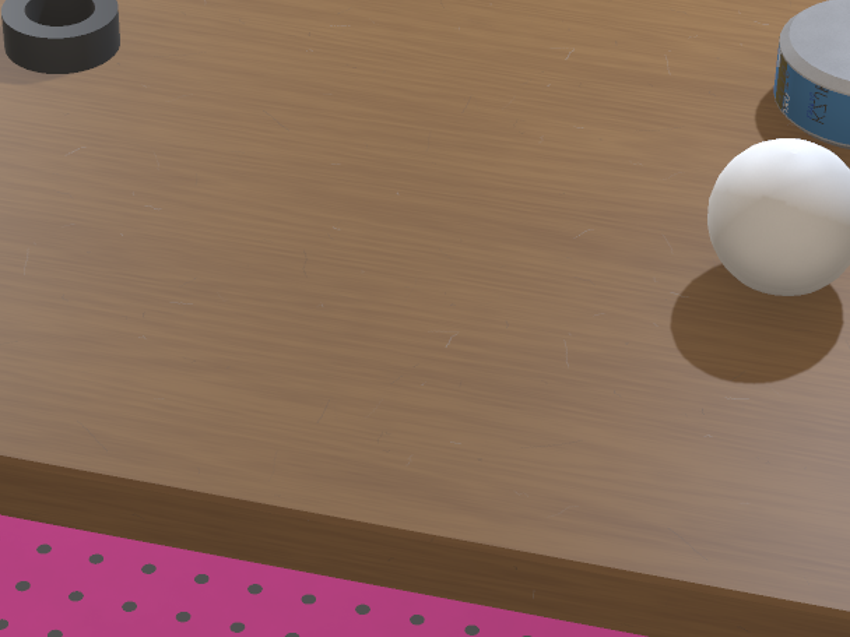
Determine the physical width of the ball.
approx. 0.062 m
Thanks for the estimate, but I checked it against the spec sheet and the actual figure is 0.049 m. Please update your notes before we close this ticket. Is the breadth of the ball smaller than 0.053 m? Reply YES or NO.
YES
